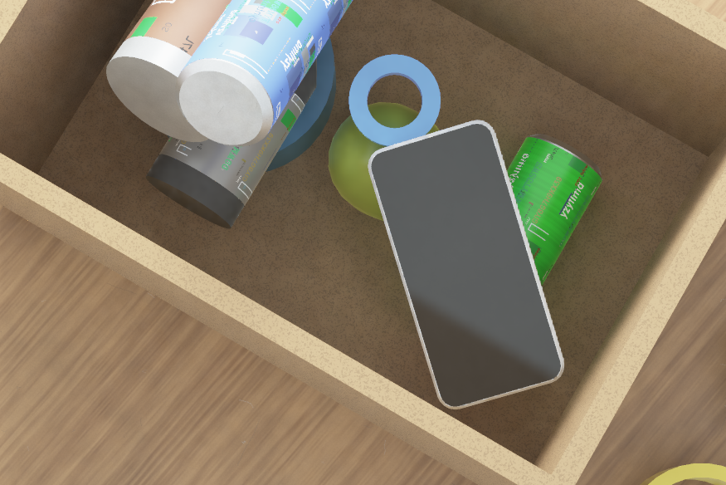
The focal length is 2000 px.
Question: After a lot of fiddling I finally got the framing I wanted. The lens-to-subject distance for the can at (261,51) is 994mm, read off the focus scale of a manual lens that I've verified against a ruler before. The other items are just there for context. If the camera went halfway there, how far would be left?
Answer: 497mm

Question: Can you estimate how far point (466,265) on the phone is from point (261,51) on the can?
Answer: 215mm

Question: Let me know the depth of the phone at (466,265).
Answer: 1144mm

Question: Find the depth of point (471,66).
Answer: 1251mm

